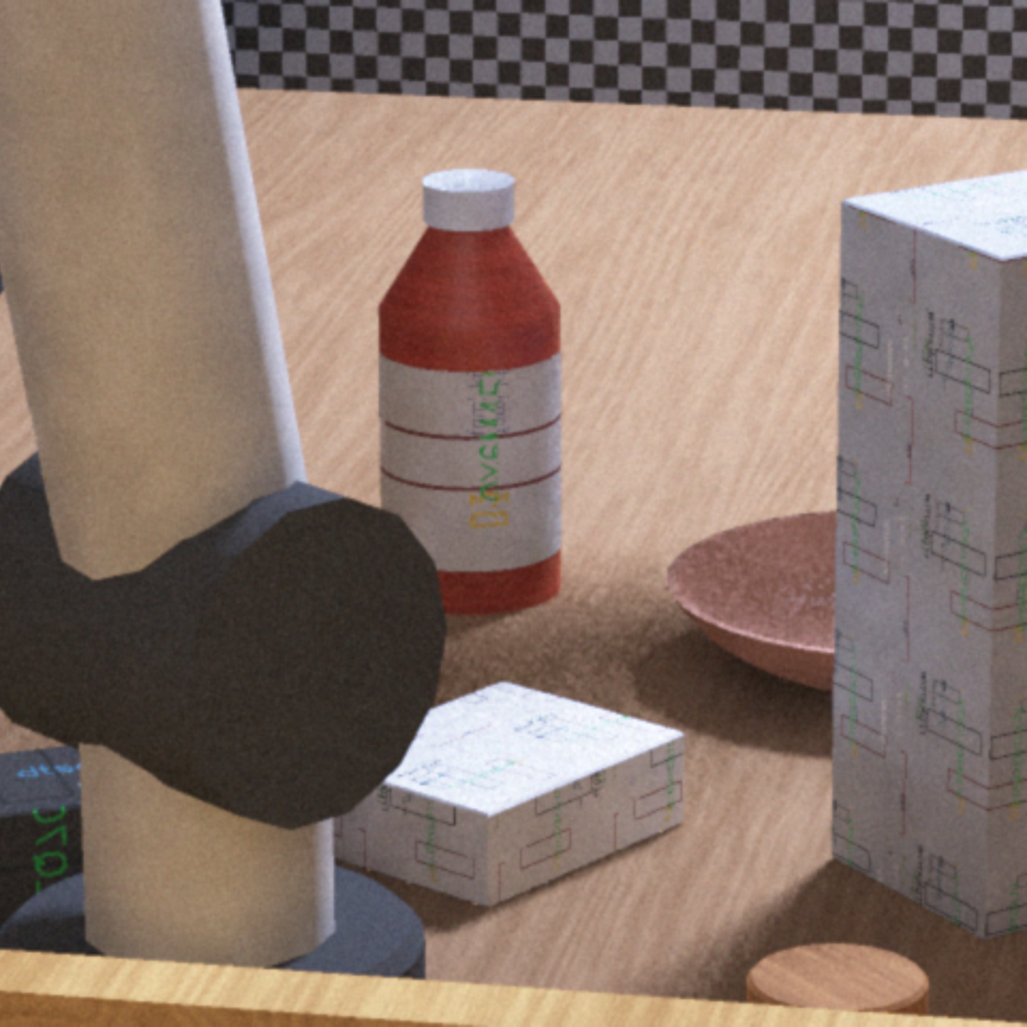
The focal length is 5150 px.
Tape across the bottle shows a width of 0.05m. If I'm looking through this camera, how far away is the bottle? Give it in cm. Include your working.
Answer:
Actual size = 5.0 cm (as stated)
Endpoints: (379, 392), (559, 392)
Size in pixels = 559 - 379 = 180 px
Depth = focal length * actual size / size in pixels = 5150 * 5.0 / 180 = 143.1 cm
